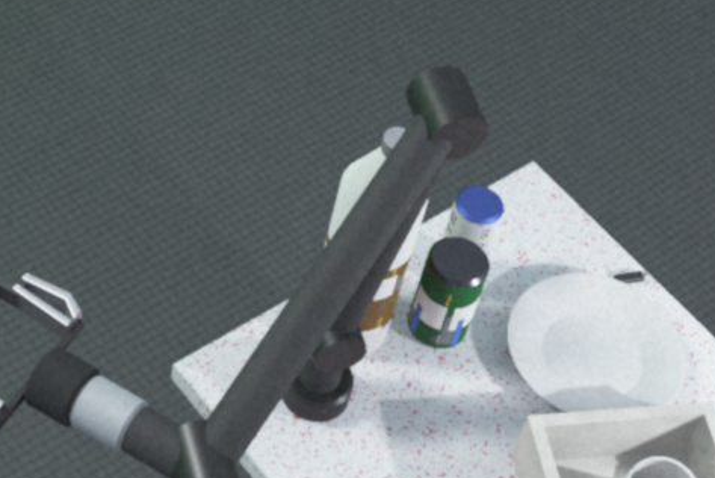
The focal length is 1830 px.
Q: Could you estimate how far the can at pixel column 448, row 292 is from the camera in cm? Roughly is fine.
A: 192
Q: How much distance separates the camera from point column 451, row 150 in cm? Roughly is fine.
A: 161
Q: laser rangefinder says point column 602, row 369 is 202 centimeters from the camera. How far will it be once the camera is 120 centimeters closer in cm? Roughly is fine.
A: 82
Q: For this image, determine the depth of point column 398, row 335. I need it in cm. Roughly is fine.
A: 201
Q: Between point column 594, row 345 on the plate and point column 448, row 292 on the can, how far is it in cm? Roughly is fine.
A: 21
